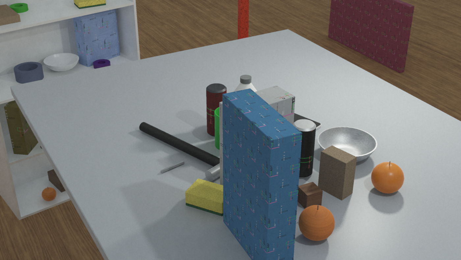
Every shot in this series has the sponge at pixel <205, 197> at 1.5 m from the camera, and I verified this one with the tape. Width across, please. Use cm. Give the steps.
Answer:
Depth = 150.0 cm (your figure)
Edges: (186, 190), (223, 201)
Size in the image = √((223 − 186)² + (201 − 190)²) = 39 px
Focal length ≈ 600 px
Real size = depth × size in the image ÷ focal length = 150.0 × 39 ÷ 600 = 9.8 cm
